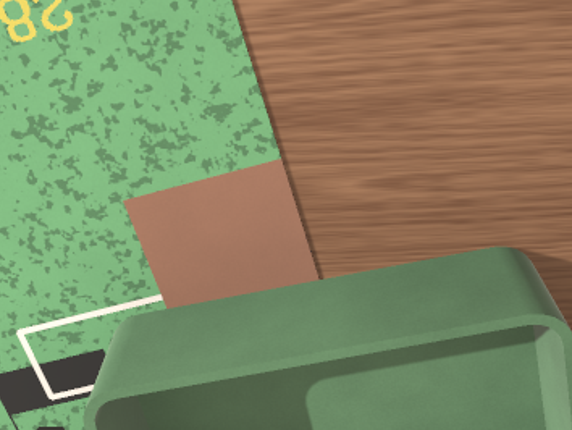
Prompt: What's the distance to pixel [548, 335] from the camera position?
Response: 21.5 cm

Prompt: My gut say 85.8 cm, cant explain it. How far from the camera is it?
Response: 21.5 cm

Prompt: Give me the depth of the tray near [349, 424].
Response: 25.3 cm

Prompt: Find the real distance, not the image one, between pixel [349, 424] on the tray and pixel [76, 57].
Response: 14.3 cm

